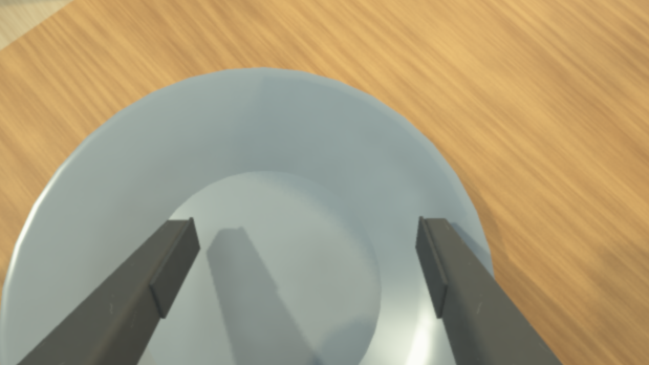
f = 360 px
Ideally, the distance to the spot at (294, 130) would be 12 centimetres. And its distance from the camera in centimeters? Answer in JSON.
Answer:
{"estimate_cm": 14}
